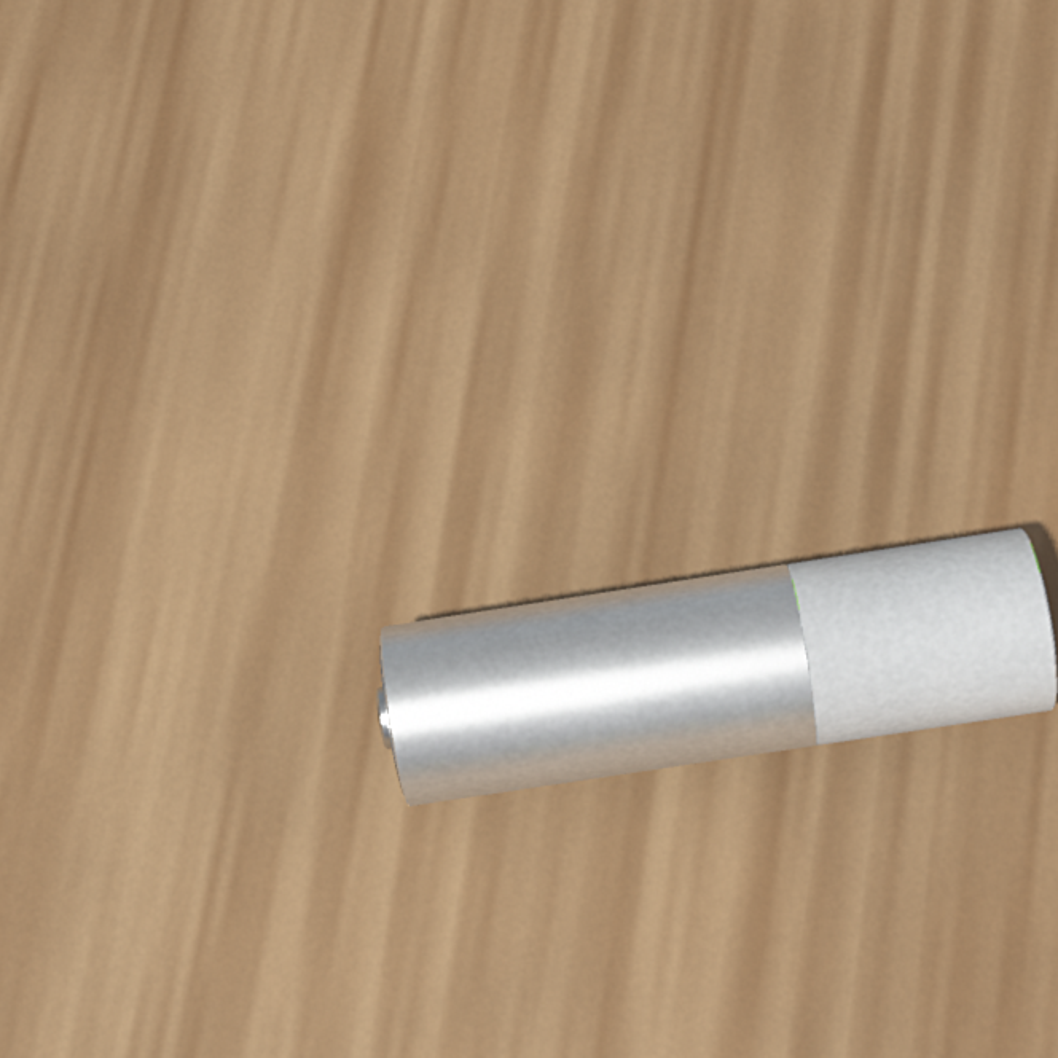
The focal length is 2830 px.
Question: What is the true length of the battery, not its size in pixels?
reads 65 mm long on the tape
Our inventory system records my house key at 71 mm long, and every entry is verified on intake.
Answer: 65 mm

